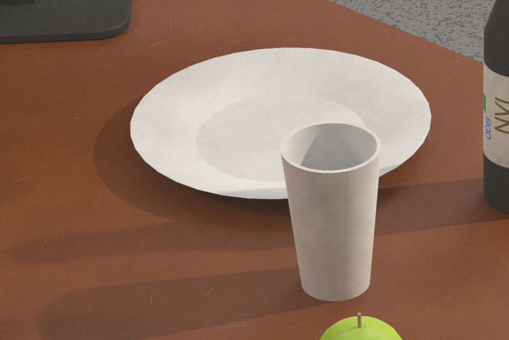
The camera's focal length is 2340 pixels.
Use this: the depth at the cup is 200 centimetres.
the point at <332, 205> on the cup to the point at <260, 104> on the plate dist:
38 centimetres.
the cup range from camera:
200 centimetres.
